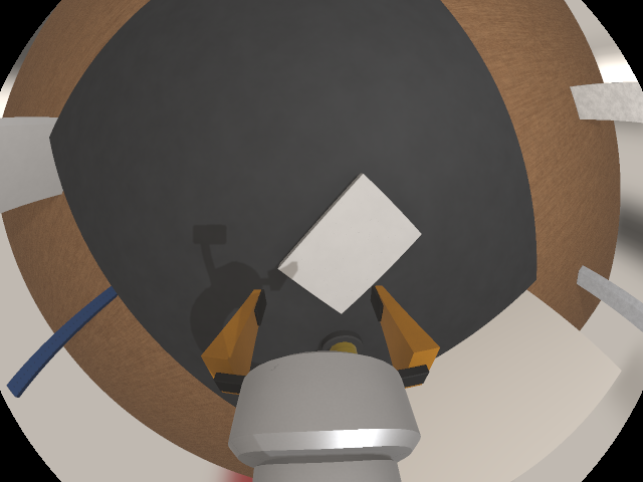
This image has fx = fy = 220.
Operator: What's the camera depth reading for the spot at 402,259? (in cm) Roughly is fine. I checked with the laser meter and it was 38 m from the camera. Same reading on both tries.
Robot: Roughly 38cm. The 38 m figure must have the wrong number or unit.
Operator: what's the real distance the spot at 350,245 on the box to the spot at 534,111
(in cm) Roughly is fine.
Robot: 175cm.
